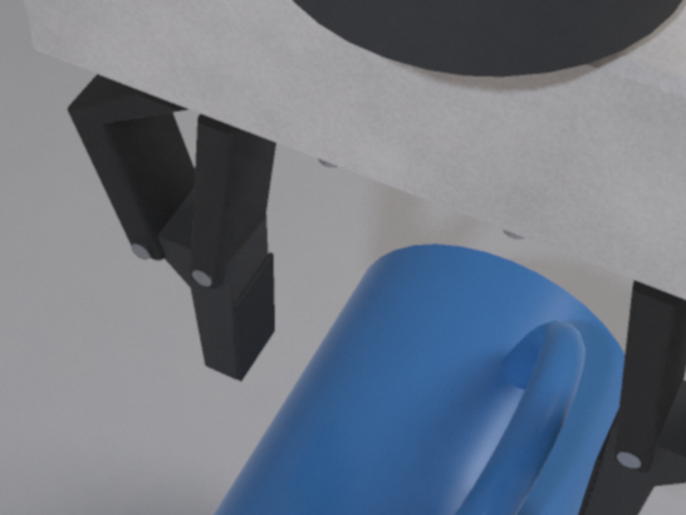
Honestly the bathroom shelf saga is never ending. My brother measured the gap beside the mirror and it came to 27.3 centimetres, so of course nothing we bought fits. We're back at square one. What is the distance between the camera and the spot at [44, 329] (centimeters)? Somewhere near 51.2 centimetres.
